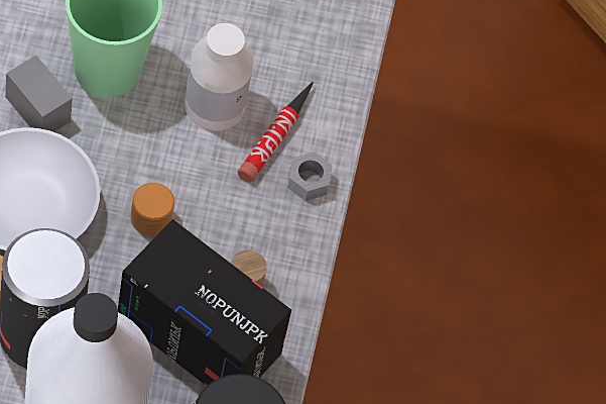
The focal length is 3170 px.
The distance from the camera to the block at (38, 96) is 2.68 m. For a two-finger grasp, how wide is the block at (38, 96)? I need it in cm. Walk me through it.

Distance = 268.0 cm (as stated)
Endpoints: (19, 113), (57, 81)
Apparent size = √((57 − 19)² + (113 − 81)²) = 50 px
Actual size = distance × apparent size ÷ focal length = 268.0 × 50 ÷ 3170 = 4.2 cm
